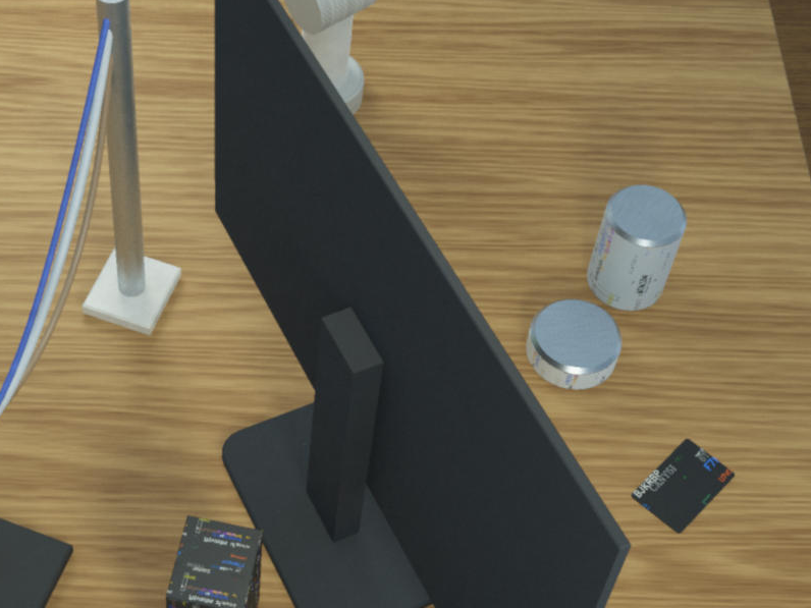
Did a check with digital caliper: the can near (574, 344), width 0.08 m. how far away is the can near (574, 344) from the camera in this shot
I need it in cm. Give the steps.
Actual size = 8.0 cm (from the question)
Opposite edges: (528, 332), (617, 356)
Size in the image = sqrt((617 - 528)^2 + (356 - 332)^2) = 92 px
Focal length ≈ 1670 px
Distance = focal length * actual size / size in the image = 1670 * 8.0 / 92 = 145.2 cm
